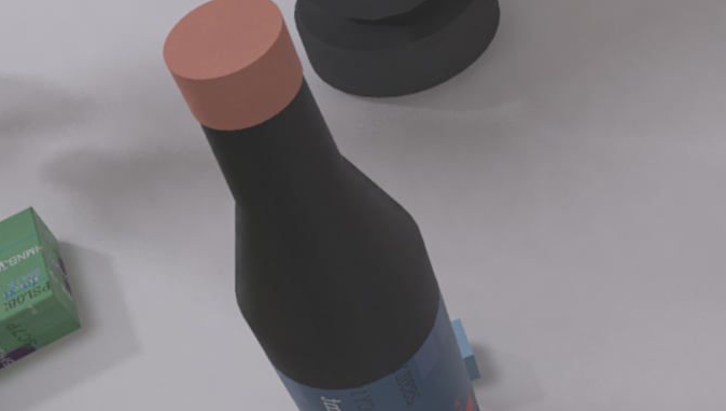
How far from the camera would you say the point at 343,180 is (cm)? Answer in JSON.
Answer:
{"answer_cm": 26.7}
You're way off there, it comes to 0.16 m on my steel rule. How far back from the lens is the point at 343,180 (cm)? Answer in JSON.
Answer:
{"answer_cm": 16}
